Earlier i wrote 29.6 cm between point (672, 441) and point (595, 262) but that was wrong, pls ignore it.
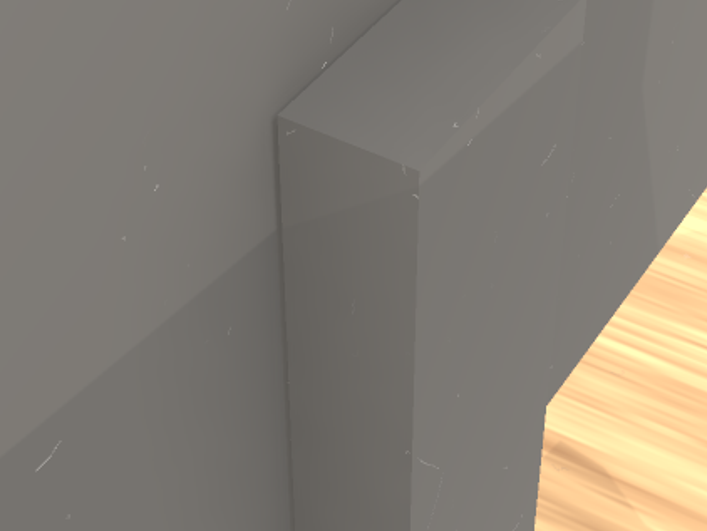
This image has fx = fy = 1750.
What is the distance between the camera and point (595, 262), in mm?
446 mm
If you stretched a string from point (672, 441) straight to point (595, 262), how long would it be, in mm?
160 mm
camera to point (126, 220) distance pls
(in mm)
242 mm
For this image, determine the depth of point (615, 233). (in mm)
453 mm
